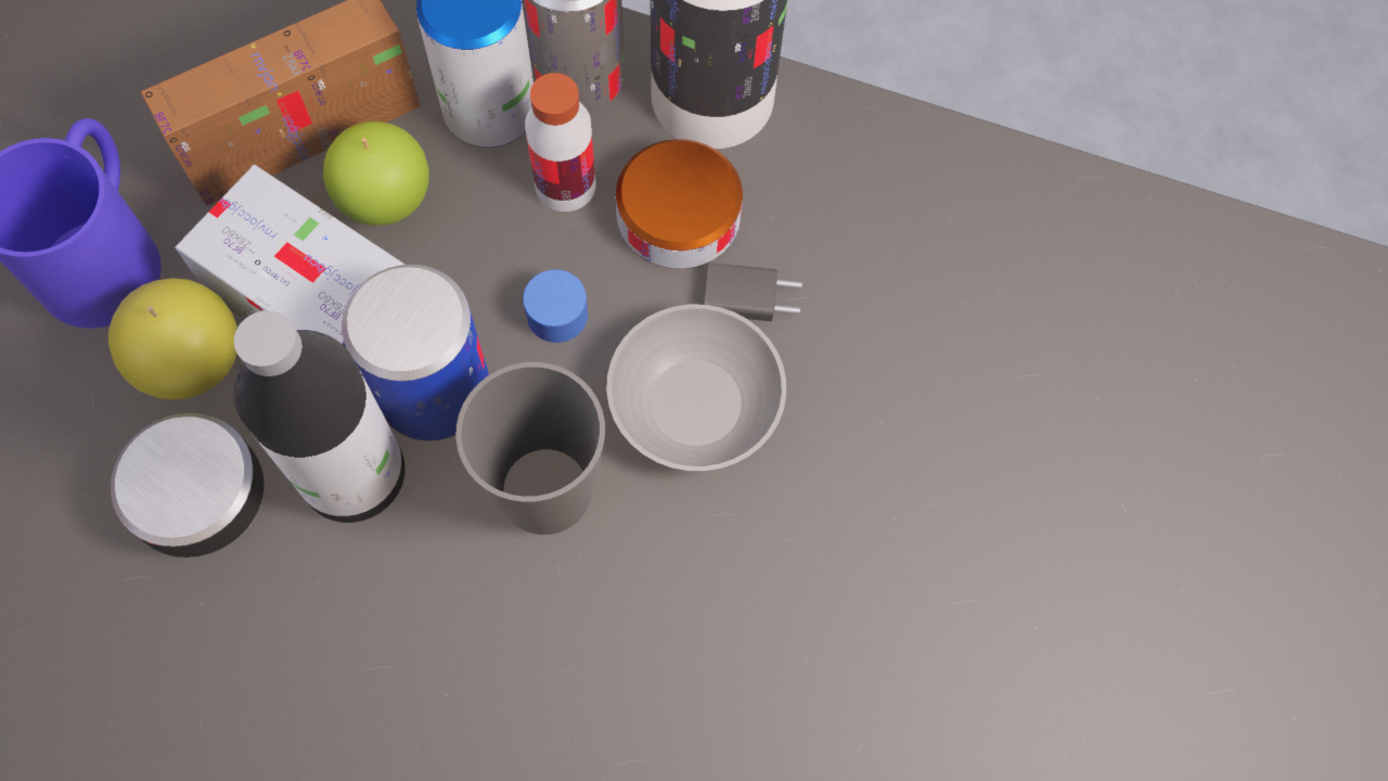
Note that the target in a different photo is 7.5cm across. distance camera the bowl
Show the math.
Actual span ≈ 11.3 cm
Endpoints: (607, 387), (785, 387)
Span in pixels = 785 − 607 = 178 px
Focal length ≈ 1370 px
Depth = focal length × actual span ÷ span in pixels = 1370 × 11.3 ÷ 178 = 87.0 cm
